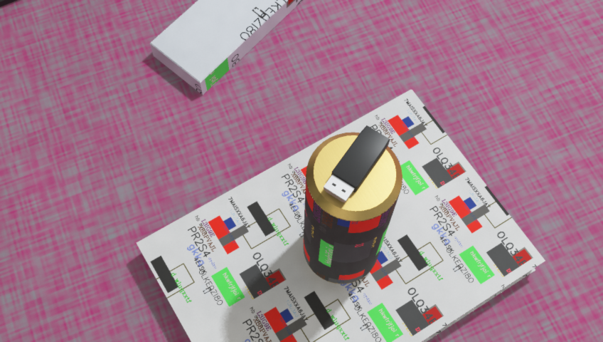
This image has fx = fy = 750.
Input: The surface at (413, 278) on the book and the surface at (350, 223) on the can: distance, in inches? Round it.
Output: 5
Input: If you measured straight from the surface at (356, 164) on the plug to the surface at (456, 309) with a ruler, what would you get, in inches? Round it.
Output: 7
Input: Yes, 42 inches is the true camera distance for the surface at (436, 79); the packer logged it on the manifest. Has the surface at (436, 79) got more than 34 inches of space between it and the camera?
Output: yes
